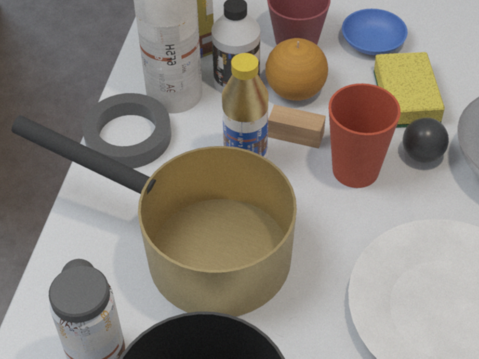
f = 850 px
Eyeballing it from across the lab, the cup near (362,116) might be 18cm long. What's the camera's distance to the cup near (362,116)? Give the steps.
True size ≈ 12.8 cm
Edges: (364, 83), (364, 187)
Apparent size = 187 − 83 = 104 px
Depth = focal length × true size / apparent size = 850 × 12.8 / 104 = 104.6 cm
